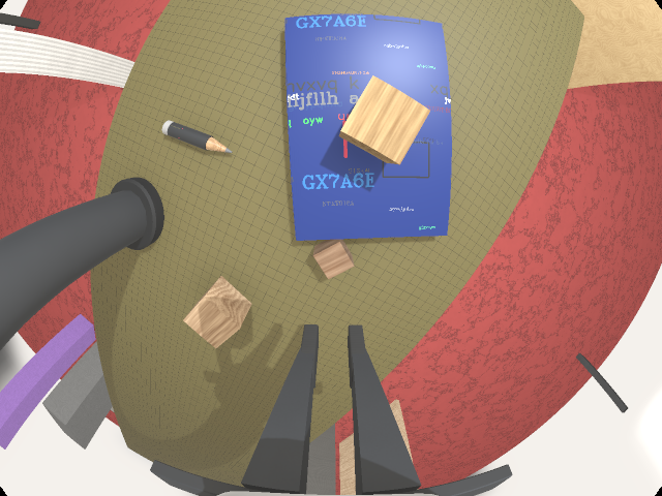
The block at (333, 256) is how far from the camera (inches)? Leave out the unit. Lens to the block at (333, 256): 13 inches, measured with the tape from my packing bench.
13
